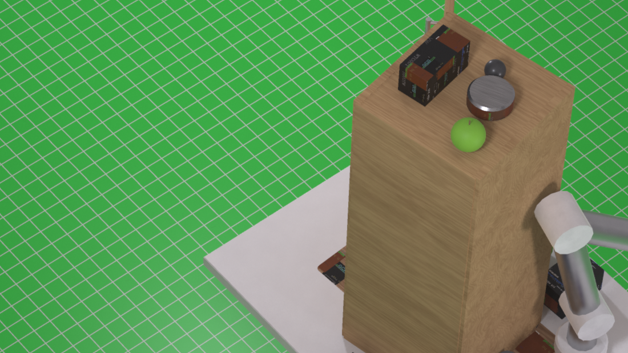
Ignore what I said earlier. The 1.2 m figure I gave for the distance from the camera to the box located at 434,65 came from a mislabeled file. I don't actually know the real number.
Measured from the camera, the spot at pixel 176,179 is 6.56 m away.
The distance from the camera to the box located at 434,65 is 4.86 m.
